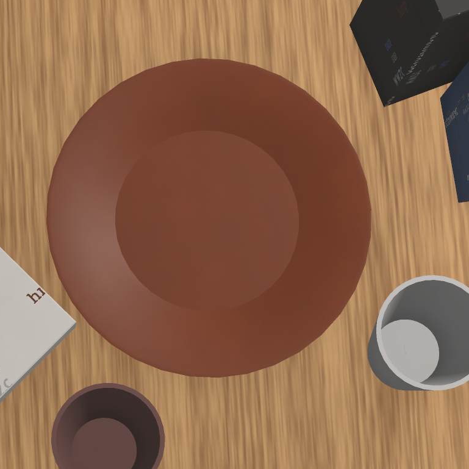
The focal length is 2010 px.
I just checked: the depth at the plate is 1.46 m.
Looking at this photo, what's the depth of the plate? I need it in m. 1.46 m
